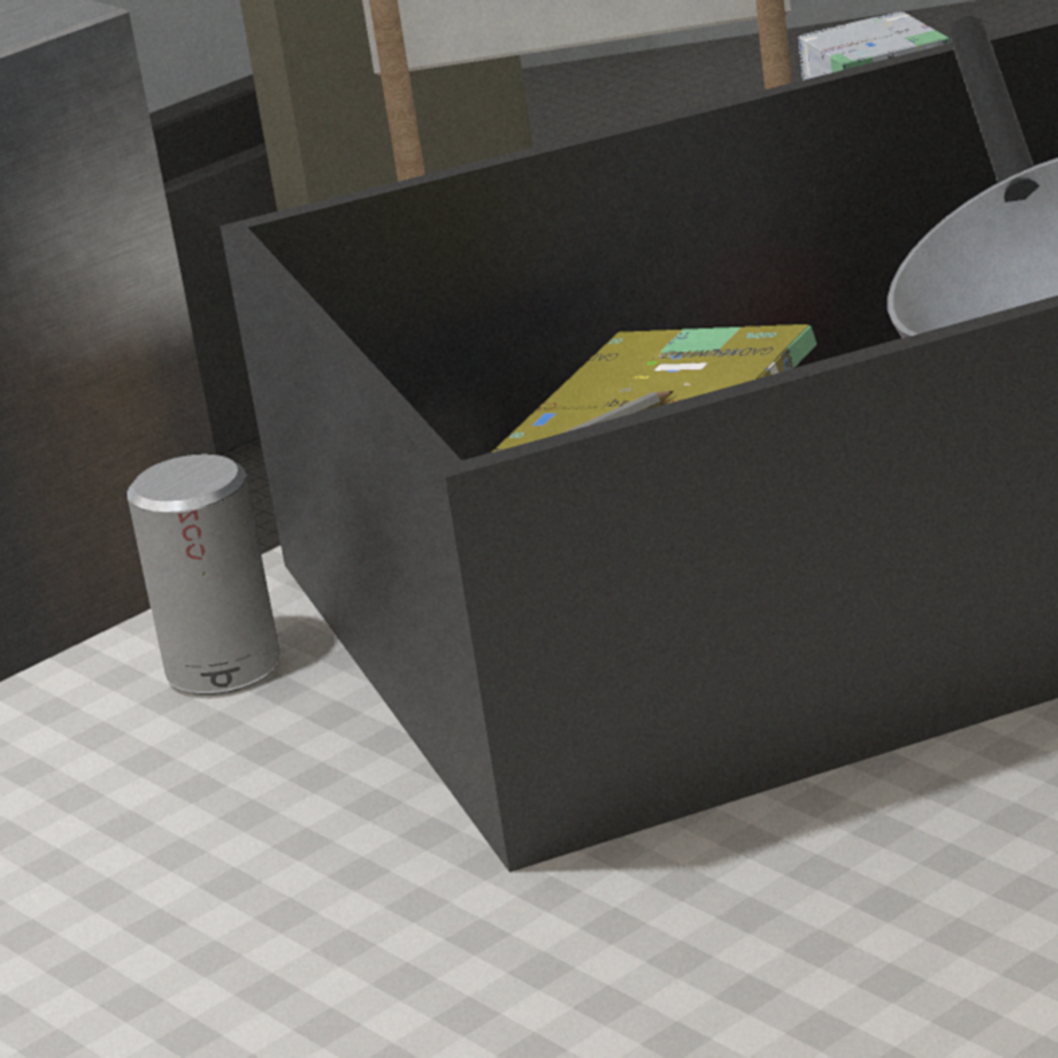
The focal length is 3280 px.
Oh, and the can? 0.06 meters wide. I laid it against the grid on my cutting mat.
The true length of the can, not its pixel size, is 0.12 meters.
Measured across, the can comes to 0.06 meters.
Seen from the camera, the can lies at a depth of 1.67 meters.
